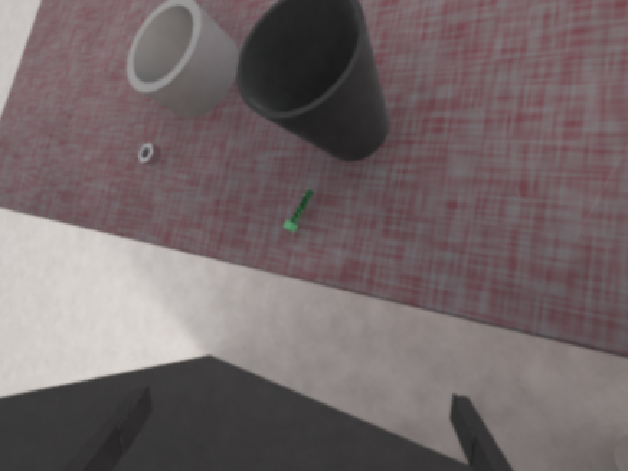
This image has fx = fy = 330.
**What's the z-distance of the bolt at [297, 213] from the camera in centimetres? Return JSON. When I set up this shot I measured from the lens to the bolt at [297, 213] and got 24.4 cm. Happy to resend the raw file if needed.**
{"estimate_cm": 24.4}

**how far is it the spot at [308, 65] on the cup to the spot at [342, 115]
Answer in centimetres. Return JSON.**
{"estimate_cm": 6.6}

